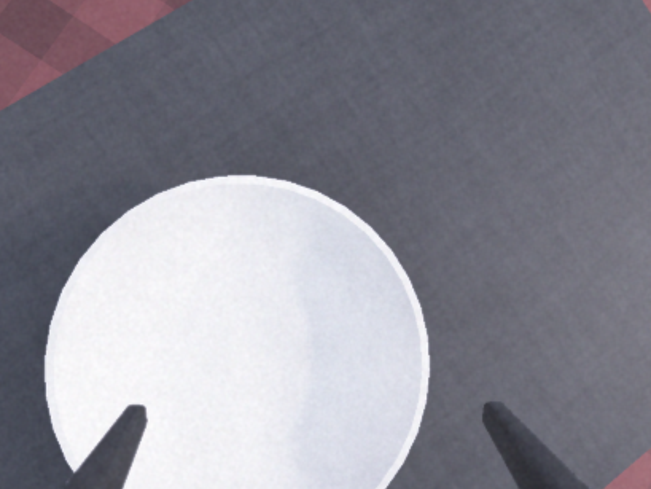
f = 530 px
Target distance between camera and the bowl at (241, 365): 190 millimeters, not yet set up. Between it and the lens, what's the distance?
230 millimeters.
